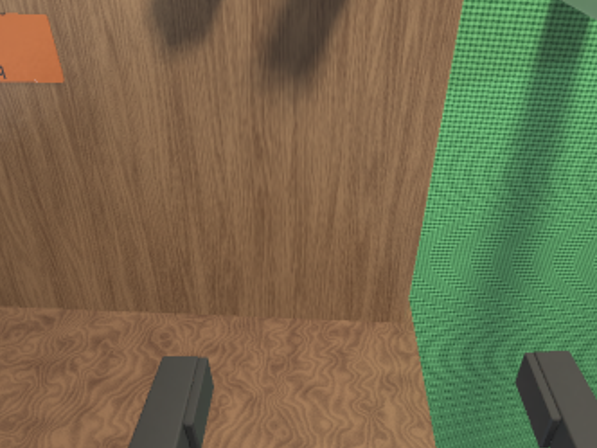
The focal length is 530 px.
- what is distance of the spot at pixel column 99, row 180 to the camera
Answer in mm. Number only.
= 523
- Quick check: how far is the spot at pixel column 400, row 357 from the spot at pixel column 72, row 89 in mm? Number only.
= 407
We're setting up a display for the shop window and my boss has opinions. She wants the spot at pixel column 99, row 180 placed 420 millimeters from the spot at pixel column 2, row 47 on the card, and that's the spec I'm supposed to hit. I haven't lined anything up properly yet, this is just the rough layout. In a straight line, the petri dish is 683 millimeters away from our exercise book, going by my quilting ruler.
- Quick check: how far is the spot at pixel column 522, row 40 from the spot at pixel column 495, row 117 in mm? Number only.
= 173
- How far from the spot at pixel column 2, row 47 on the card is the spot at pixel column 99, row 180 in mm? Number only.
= 132
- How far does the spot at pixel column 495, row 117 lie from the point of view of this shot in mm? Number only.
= 1229
